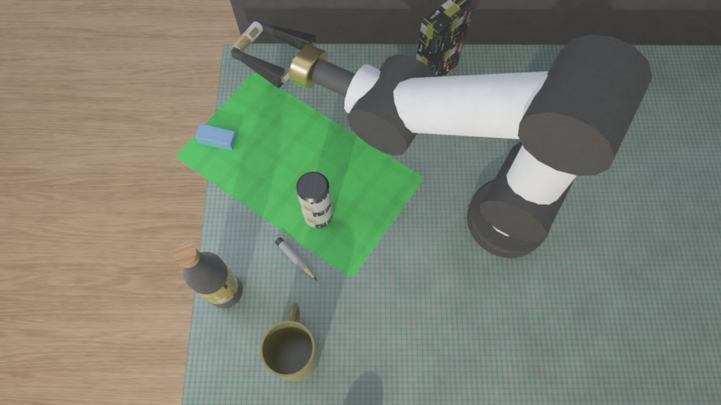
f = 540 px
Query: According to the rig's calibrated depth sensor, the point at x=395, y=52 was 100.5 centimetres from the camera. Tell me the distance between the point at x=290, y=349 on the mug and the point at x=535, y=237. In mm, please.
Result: 392 millimeters.
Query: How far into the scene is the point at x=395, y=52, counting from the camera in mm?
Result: 1005 millimeters.
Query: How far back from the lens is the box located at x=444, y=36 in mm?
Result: 853 millimeters.
